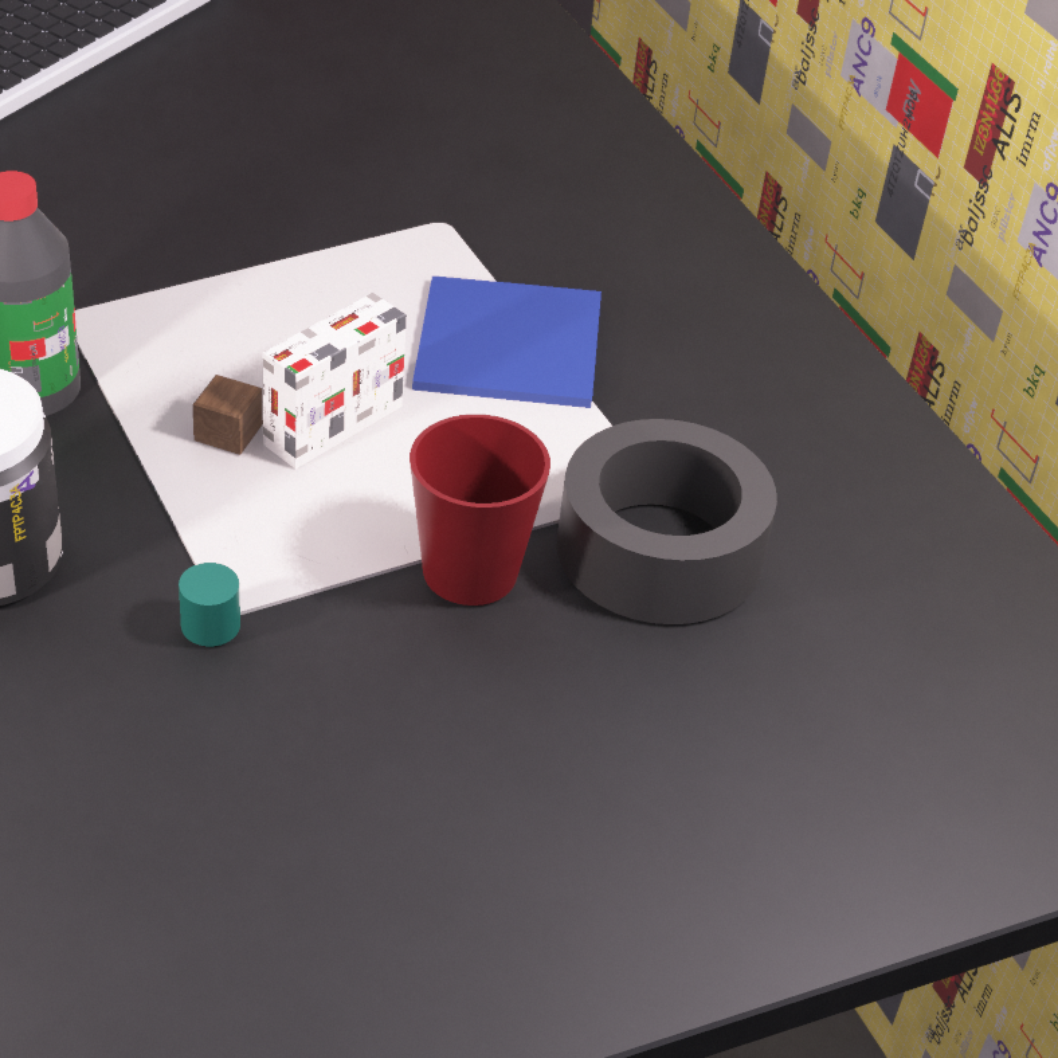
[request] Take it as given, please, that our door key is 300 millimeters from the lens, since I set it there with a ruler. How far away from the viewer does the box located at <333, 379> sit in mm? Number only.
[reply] 1164
